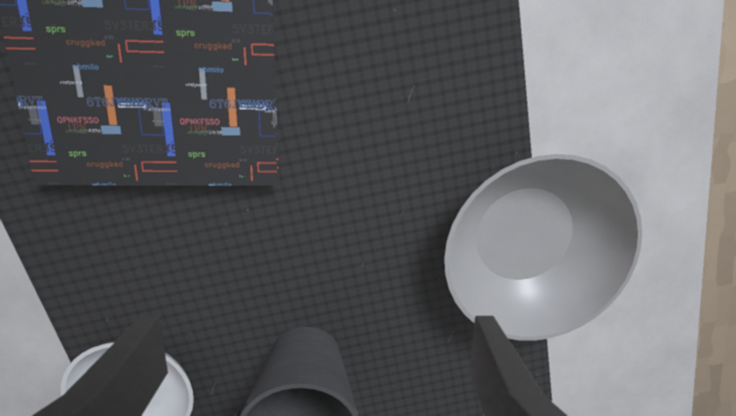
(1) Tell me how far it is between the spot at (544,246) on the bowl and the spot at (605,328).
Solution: 0.1 m.
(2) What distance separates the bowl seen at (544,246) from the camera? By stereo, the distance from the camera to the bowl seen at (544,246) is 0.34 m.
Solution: 0.34 m.
